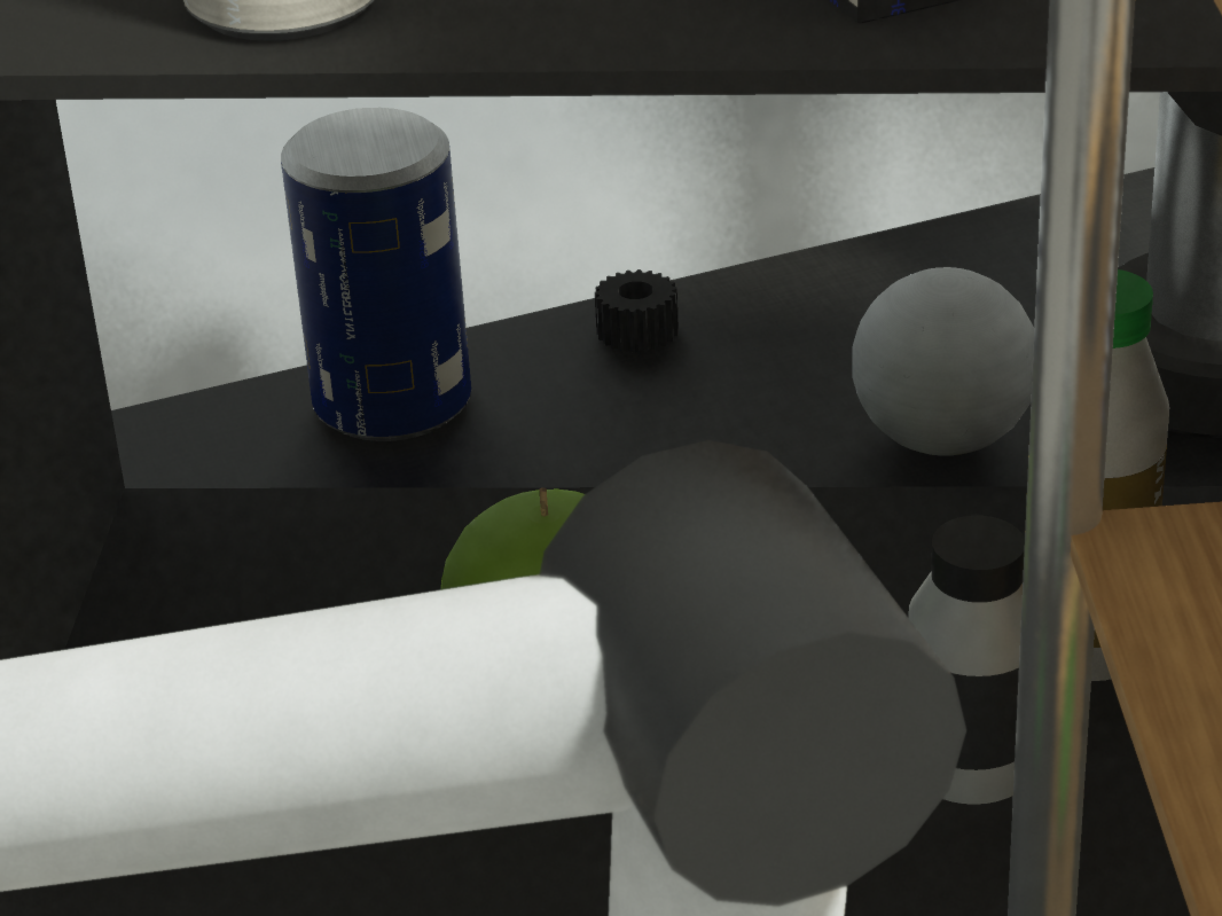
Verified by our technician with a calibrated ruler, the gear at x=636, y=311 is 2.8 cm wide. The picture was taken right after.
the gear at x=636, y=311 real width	2.8 cm.
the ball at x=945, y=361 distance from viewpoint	86.6 cm.
